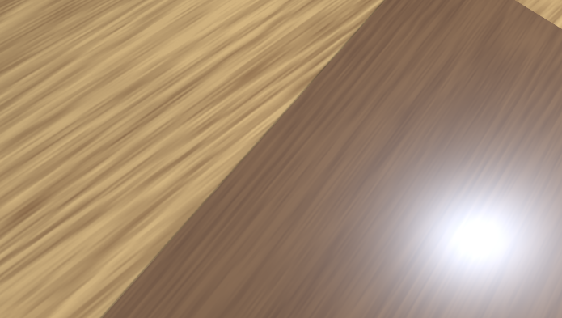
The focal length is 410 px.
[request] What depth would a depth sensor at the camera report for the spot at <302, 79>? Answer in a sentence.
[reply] The spot at <302, 79> sits about 0.212 m away.
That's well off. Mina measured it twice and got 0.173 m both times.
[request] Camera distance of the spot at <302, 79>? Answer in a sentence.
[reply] The depth is 0.173 m.
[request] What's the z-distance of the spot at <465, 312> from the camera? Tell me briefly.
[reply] 0.144 m from the camera.
